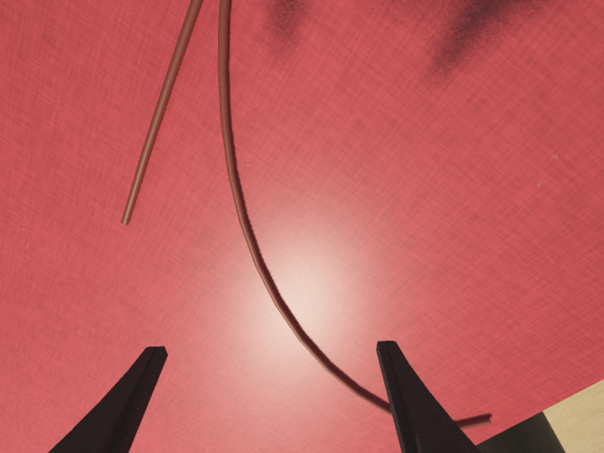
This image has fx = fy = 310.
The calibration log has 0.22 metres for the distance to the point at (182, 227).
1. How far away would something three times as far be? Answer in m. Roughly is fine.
0.66 metres
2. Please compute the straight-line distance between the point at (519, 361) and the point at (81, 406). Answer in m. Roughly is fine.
0.42 metres
